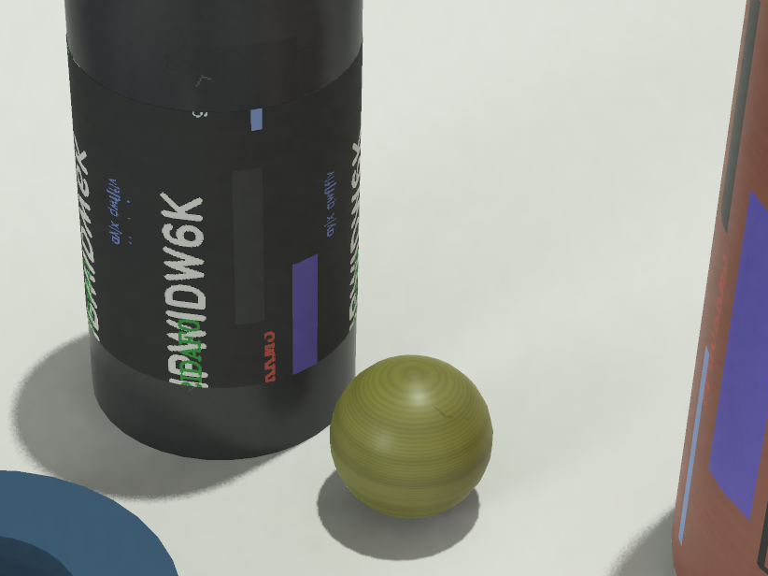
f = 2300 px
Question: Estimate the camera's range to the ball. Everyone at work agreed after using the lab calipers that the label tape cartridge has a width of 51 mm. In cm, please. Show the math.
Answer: True size ≈ 2.4 cm
Opposite edges: (353, 494), (468, 379)
Size in pixels = √((468 − 353)² + (494 − 379)²) = 163 px
Depth = focal length × true size / size in pixels = 2300 × 2.4 / 163 = 33.9 cm
